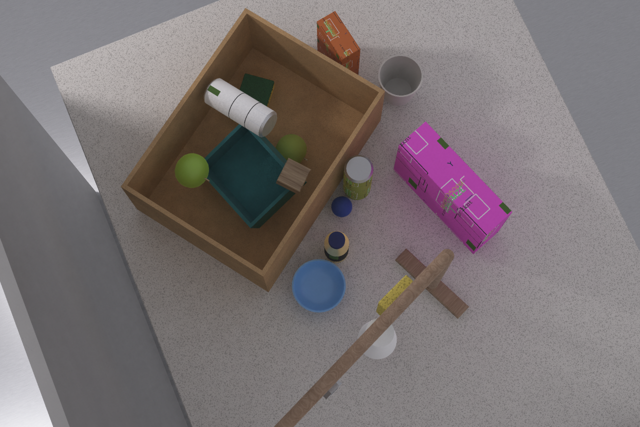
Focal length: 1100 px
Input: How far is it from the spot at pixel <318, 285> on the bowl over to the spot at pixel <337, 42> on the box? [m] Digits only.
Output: 0.45
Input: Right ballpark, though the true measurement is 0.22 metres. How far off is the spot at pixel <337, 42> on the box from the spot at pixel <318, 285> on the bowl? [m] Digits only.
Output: 0.22
